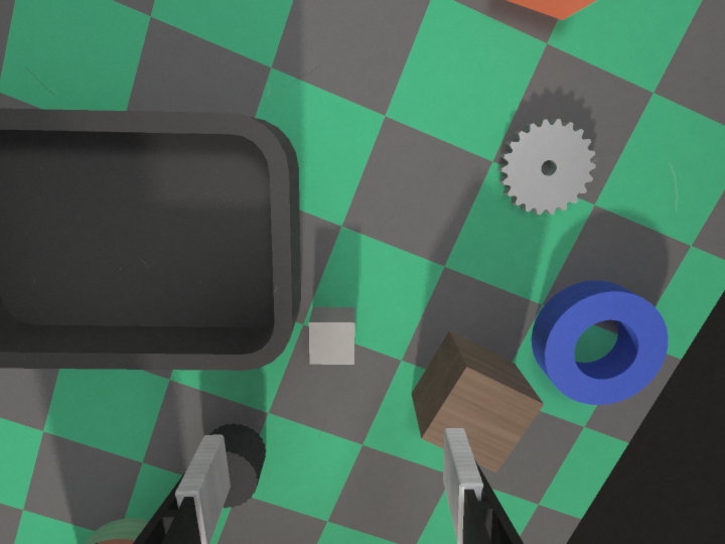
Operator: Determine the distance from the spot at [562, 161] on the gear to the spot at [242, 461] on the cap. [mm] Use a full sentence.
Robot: The spot at [562, 161] on the gear and the spot at [242, 461] on the cap are 216 millimeters apart.
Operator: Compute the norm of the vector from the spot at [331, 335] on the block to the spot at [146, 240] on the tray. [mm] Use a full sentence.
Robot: As the crow flies, the spot at [331, 335] on the block to the spot at [146, 240] on the tray is 103 millimeters.
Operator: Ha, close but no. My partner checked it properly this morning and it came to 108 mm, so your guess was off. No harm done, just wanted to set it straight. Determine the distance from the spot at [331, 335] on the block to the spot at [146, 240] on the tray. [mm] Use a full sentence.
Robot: A straight line from the spot at [331, 335] on the block to the spot at [146, 240] on the tray would be 108 millimeters long.
